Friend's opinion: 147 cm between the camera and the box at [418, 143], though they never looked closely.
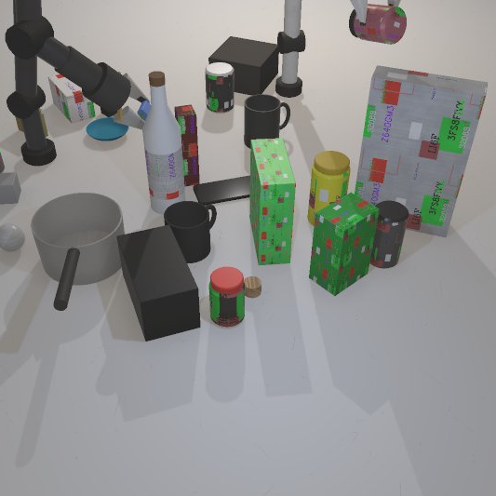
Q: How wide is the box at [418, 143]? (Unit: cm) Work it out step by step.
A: Depth: about 125.1 cm
Edge pixels: (362, 143), (467, 159)
Size in pixels = sqrt((467 - 362)^2 + (159 - 143)^2) = 106 px
Focal length: about 650 px
Real size = depth * size in pixels / focal length = 125.1 * 106 / 650 = 20.4 cm
